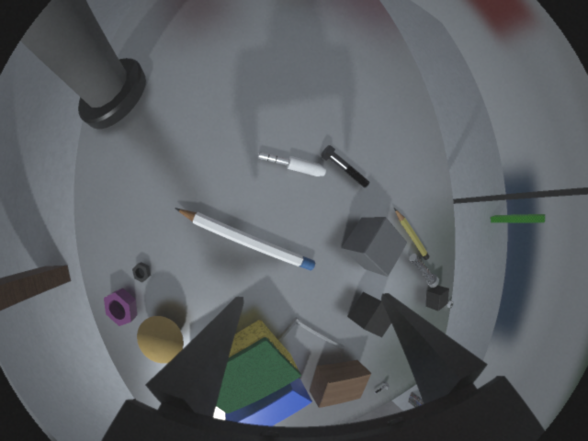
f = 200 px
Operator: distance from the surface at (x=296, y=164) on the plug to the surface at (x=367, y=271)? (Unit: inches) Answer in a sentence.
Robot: The Euclidean distance from the surface at (x=296, y=164) on the plug to the surface at (x=367, y=271) measures 5.7 in.
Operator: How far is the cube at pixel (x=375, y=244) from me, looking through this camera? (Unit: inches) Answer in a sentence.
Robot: The cube at pixel (x=375, y=244) is at a depth of 6.9 in.
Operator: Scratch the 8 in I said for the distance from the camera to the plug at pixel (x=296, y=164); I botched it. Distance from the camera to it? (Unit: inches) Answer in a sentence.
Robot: Measured from the camera, the plug at pixel (x=296, y=164) is 7.3 in away.
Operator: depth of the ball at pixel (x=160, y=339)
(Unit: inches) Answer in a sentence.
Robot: The ball at pixel (x=160, y=339) is at a depth of 4.8 in.
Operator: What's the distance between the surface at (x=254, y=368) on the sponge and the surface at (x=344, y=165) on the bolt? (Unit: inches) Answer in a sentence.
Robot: A string stretched from the surface at (x=254, y=368) on the sponge to the surface at (x=344, y=165) on the bolt would measure 8.4 in.
